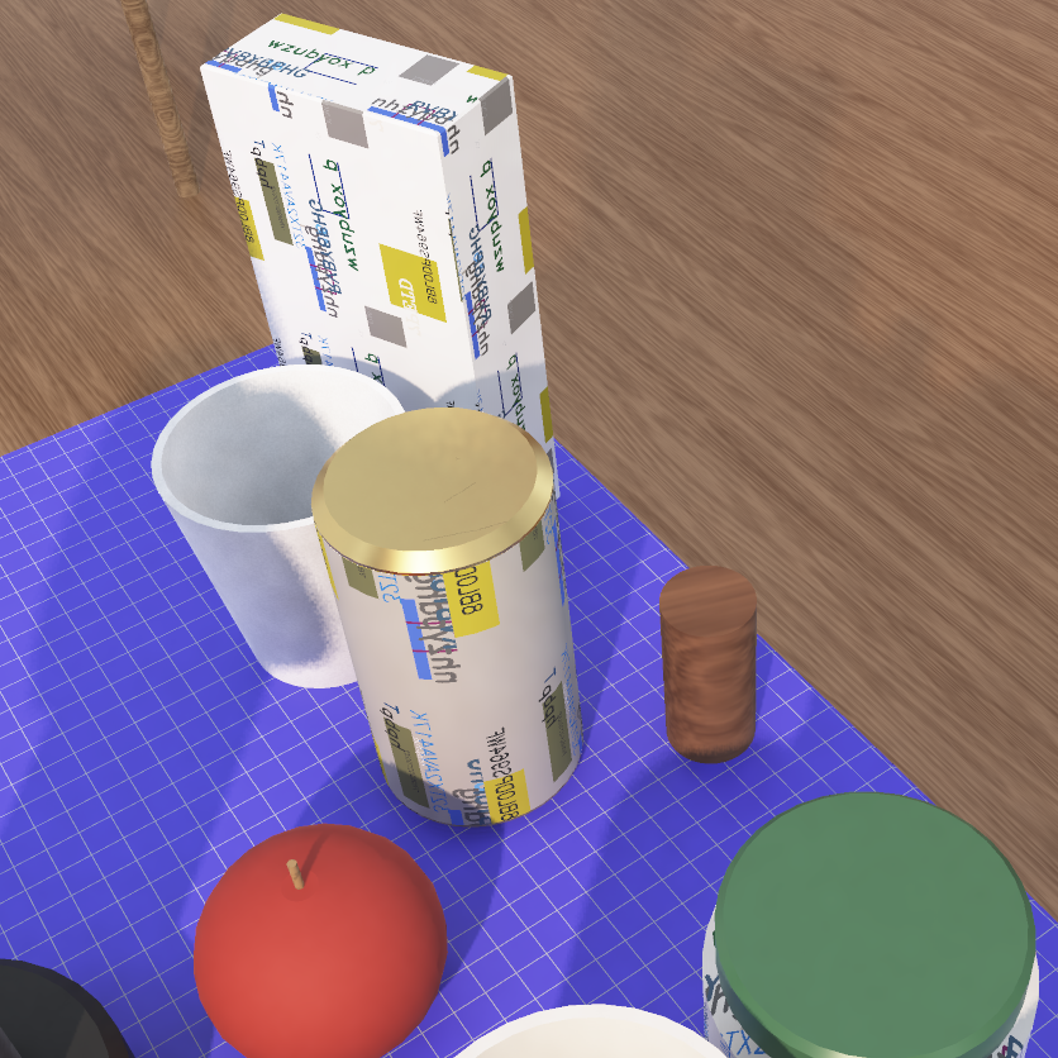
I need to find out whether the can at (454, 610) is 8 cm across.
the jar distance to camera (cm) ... 35
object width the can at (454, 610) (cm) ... 6
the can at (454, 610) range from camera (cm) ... 42
